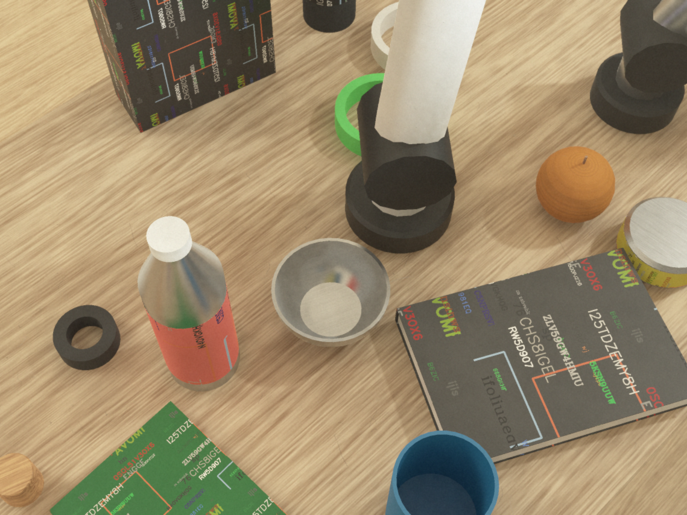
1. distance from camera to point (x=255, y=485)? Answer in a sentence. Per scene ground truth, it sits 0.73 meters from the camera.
That's given as 0.73 meters.
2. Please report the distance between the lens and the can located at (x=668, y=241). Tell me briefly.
Depth: 0.83 meters.
